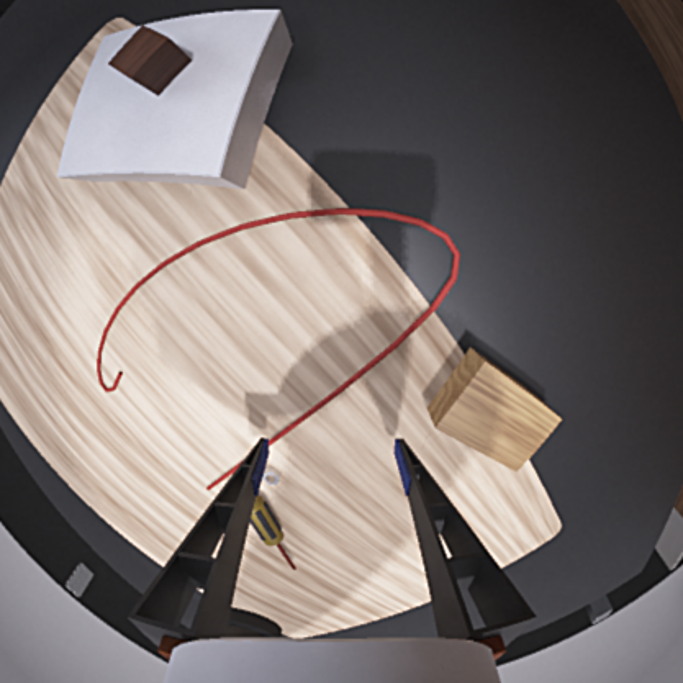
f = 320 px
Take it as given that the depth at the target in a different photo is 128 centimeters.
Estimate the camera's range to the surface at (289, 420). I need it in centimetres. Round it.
approximately 16 centimeters
